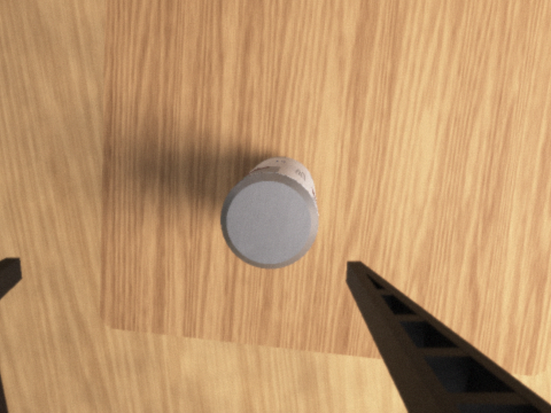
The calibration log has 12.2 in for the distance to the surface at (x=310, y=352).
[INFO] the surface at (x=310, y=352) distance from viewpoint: 12.2 in.
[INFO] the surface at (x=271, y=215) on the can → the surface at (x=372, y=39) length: 5.4 in.
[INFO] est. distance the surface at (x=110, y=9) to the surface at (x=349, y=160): 6.4 in.
